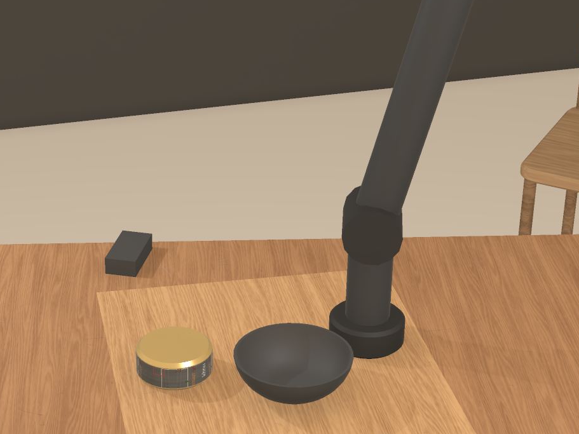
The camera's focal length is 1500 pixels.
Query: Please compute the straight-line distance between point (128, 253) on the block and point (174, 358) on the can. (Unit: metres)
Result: 0.27 m
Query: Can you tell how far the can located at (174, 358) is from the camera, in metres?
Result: 1.64 m
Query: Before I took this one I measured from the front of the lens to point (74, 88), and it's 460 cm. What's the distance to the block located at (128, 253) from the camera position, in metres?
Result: 1.9 m
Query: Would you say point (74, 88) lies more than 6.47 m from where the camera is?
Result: no
